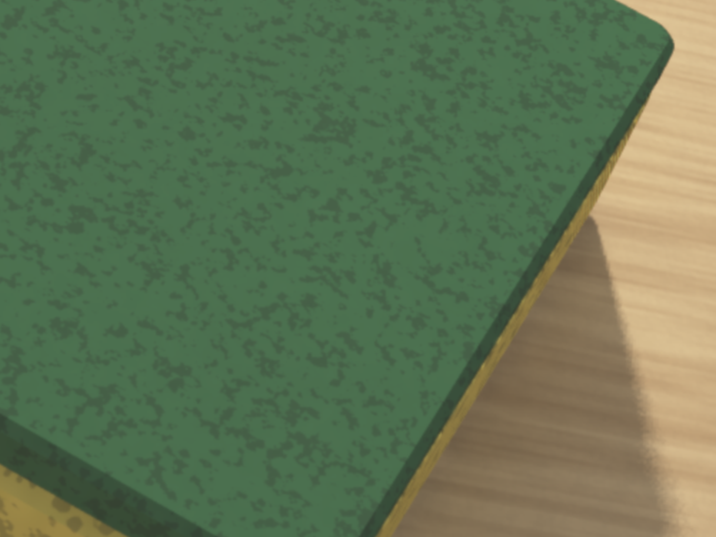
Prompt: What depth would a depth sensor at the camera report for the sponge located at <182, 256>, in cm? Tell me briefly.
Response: About 30.7 cm.

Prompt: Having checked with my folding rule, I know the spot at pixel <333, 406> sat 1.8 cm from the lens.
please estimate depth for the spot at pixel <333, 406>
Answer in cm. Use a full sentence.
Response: About 30 cm, going by the photo. Is 1.8 cm a typo?

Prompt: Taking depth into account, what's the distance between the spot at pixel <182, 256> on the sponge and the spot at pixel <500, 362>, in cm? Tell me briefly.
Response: About 5.4 cm.

